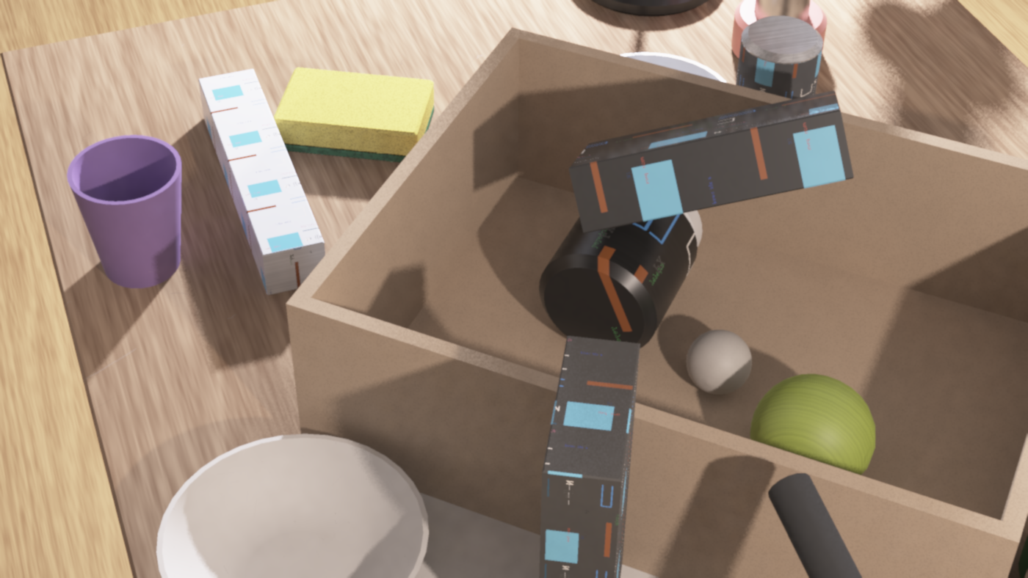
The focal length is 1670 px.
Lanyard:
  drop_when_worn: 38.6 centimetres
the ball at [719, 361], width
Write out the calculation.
Depth ~ 100.6 cm
Endpoints: (686, 361), (751, 361)
Size in the image = 751 - 686 = 65 px
Real size = depth * size in the image / focal length = 100.6 * 65 / 1670 = 3.9 cm
